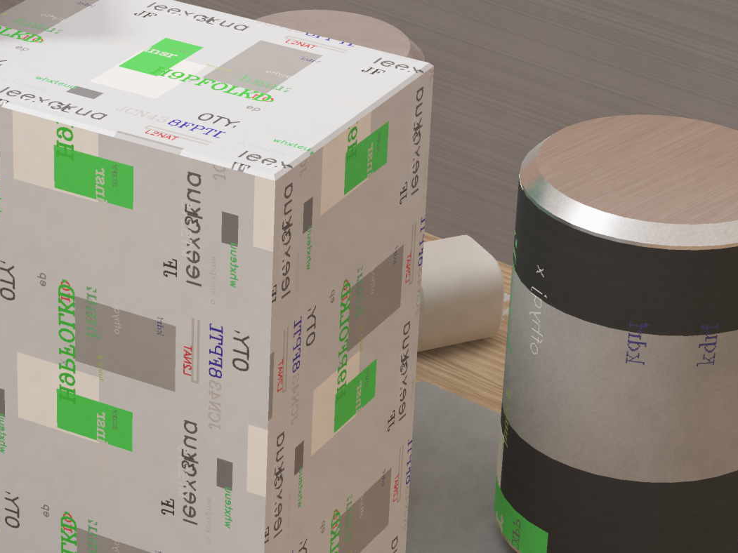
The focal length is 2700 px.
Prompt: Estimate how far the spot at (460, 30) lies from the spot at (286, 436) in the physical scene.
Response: Roughly 0.587 m

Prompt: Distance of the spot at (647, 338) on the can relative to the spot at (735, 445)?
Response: Roughly 0.043 m

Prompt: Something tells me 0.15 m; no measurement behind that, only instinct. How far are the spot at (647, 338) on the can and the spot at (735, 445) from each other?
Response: Roughly 0.043 m

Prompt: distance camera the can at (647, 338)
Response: Roughly 0.671 m

